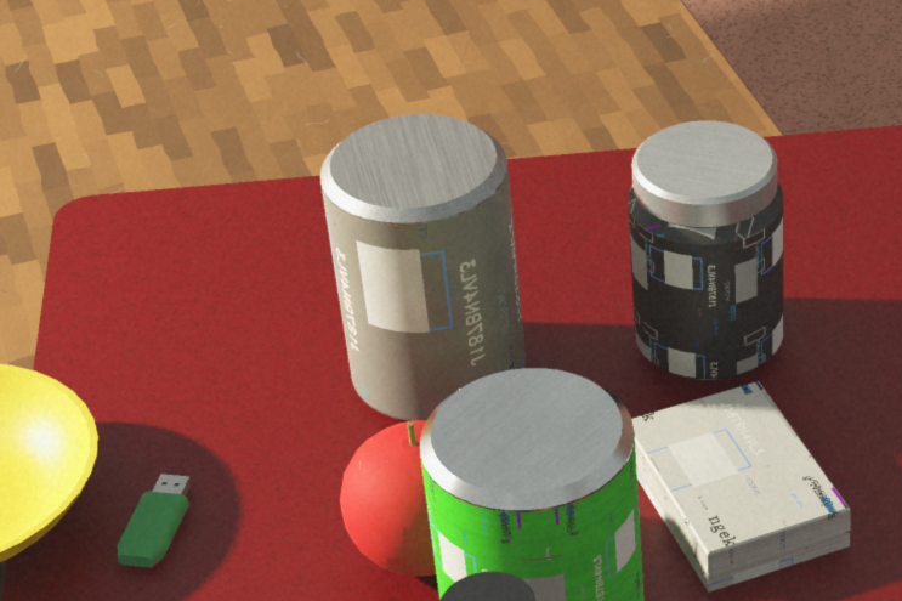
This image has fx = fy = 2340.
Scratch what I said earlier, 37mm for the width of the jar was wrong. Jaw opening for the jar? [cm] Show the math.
Depth ~ 96.5 cm
Endpoints: (630, 250), (783, 250)
Size in pixels = 783 - 630 = 153 px
True size = depth * size in pixels / focal length = 96.5 * 153 / 2340 = 6.3 cm
